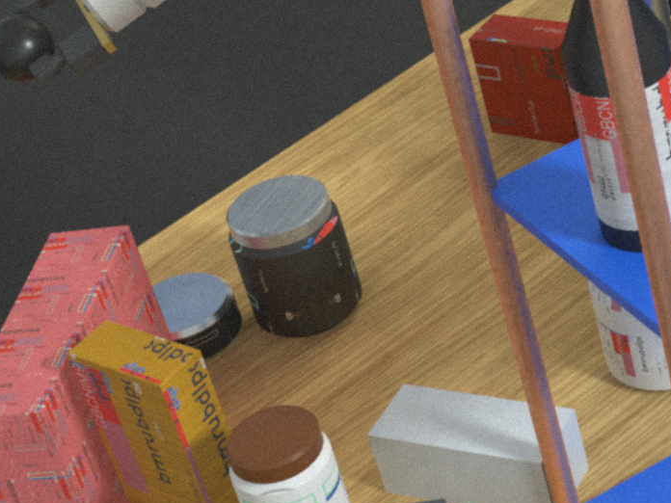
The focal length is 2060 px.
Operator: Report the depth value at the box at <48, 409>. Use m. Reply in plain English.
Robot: The camera is separated from the box at <48, 409> by 1.36 m.
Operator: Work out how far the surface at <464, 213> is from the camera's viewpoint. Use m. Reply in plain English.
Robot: The range from the camera to the surface at <464, 213> is 1.68 m.
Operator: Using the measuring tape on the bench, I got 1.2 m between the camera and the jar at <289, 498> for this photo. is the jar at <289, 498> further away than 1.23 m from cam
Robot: no
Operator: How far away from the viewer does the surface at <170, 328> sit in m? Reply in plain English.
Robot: In camera coordinates, the surface at <170, 328> has a depth of 1.53 m.
